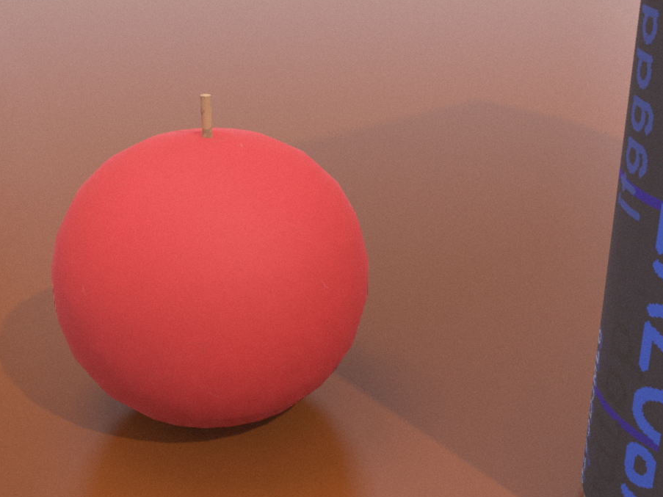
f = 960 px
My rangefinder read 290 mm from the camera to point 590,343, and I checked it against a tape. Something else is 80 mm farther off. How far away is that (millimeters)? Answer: 370 mm.
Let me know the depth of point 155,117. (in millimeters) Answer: 540 mm.
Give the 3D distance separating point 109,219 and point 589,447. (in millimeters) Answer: 118 mm.
